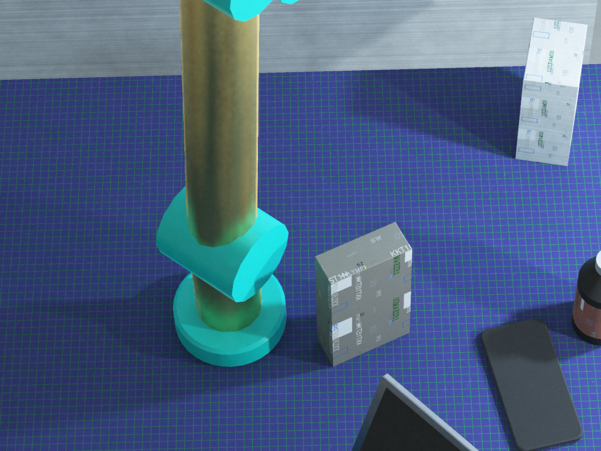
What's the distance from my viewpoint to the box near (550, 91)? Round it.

About 2.4 meters from the camera.

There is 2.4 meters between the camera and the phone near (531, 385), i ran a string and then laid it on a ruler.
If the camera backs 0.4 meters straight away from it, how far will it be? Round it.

That would be 2.8 meters.

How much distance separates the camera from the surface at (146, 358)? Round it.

The depth is 2.4 meters.

